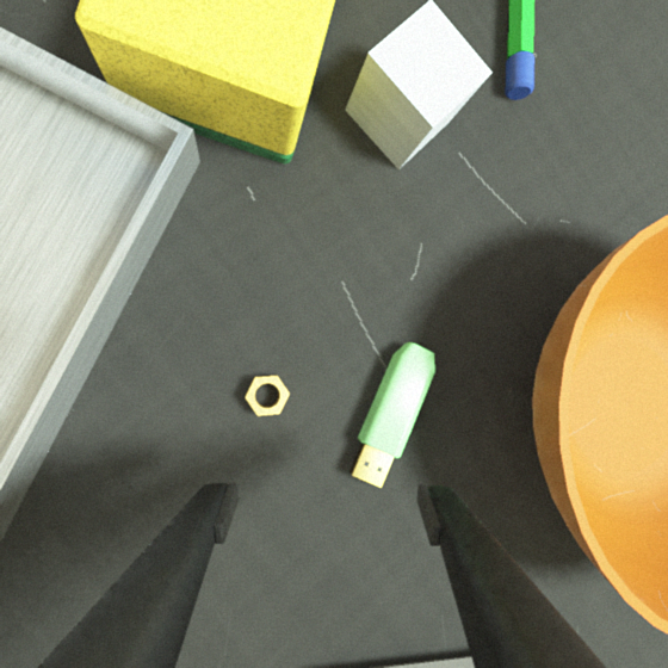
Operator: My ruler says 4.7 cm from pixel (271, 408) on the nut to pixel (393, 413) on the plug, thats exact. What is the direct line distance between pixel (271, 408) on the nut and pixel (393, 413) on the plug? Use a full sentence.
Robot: The segment joining pixel (271, 408) on the nut and pixel (393, 413) on the plug has a length of 4.7 cm.
